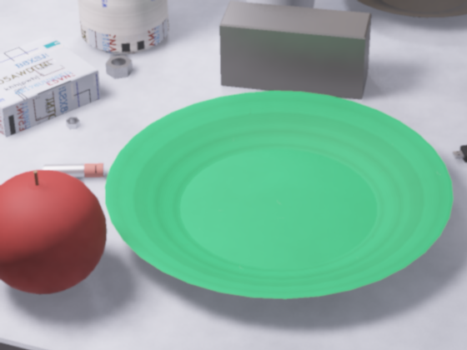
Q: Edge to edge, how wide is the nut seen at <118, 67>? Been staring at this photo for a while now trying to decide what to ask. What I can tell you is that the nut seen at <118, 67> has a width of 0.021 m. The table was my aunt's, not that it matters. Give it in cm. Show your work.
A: Physical size = 2.1 cm (given)
Answer: 2.1 cm
